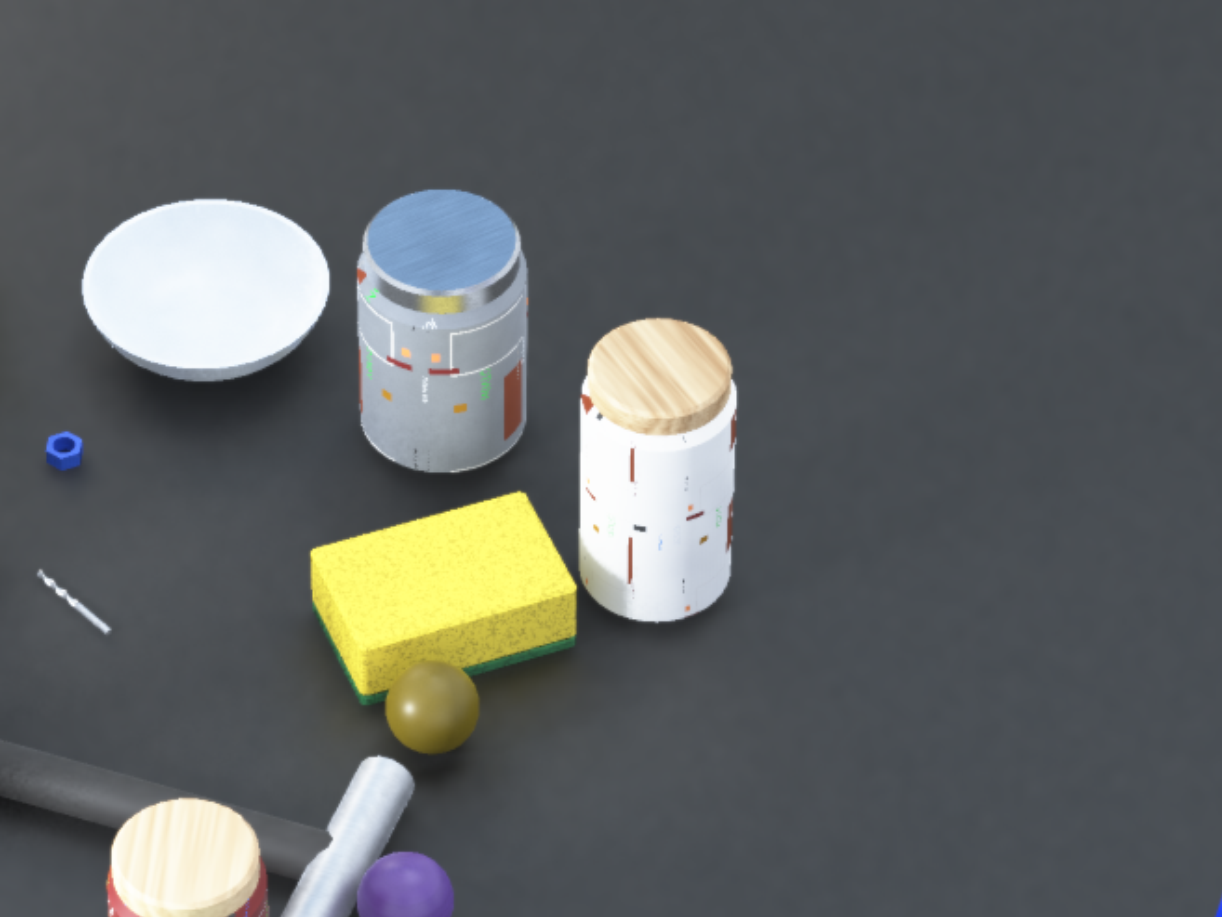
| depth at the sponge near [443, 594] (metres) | 2.71 |
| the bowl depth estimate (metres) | 2.91 |
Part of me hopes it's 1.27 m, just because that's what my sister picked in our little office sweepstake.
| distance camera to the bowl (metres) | 2.91 |
